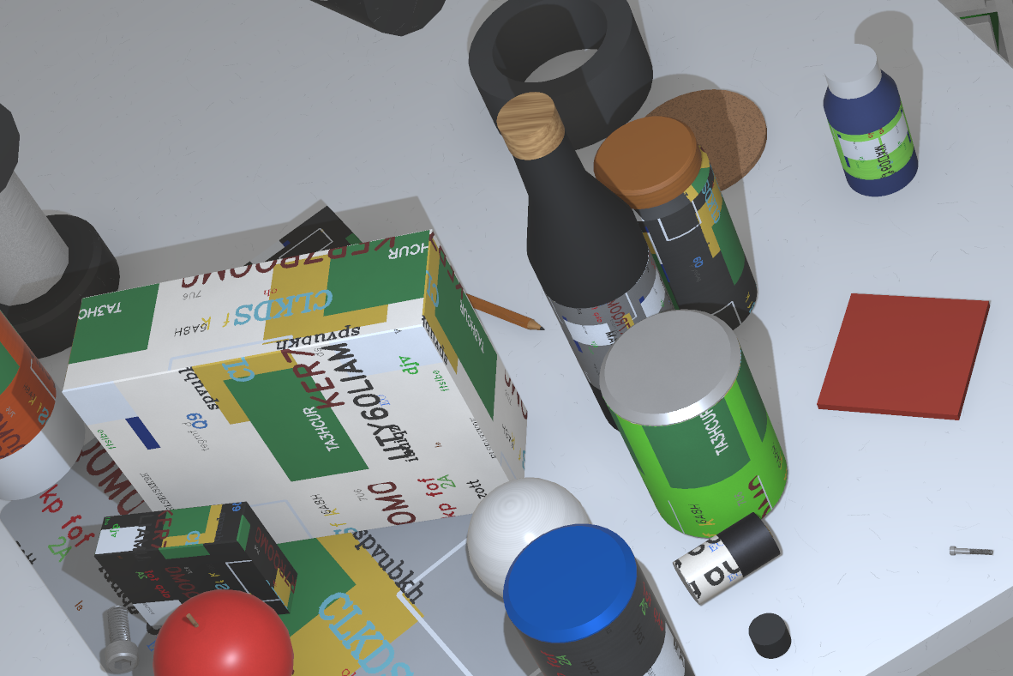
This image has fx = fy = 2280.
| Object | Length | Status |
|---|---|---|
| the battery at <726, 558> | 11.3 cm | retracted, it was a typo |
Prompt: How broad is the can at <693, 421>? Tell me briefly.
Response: Probably around 7.2 cm.

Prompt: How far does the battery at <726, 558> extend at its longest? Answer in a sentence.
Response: I'd put the battery at <726, 558> at 5.2 cm.

